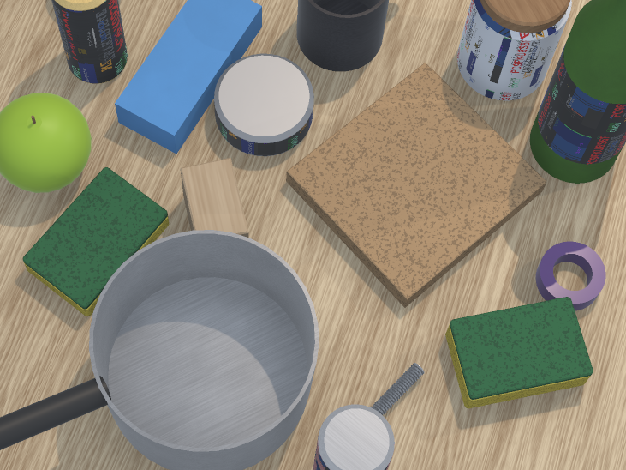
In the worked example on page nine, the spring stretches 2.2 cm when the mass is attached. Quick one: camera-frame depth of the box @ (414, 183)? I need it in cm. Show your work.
True span ≈ 16.2 cm
Opposite edges: (343, 241), (485, 121)
Apparent span = sqrt((485 - 343)^2 + (241 - 121)^2) = 186 px
Focal length ≈ 1420 px
Distance = focal length * true span / apparent span = 1420 * 16.2 / 186 = 123.7 cm
